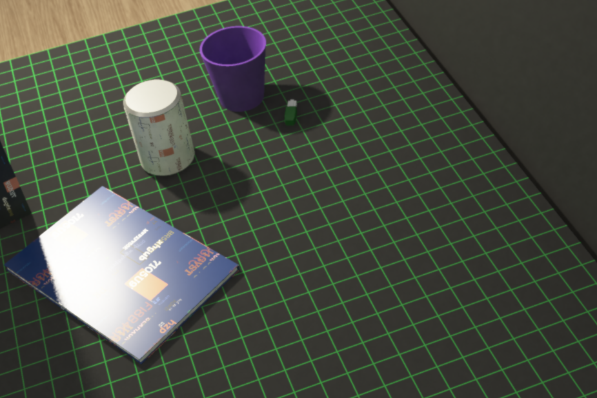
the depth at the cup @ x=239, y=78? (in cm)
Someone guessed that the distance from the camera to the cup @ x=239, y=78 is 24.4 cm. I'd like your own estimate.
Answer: Roughly 124.9 cm.
